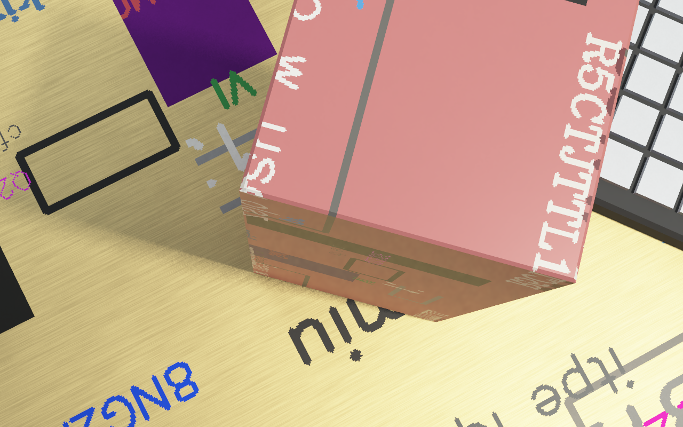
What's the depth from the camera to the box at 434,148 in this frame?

21.8 cm

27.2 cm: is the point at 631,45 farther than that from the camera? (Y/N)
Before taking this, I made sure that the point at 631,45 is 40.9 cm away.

Y

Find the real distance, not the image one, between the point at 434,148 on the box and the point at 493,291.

6.2 cm

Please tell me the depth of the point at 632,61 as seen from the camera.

40.8 cm

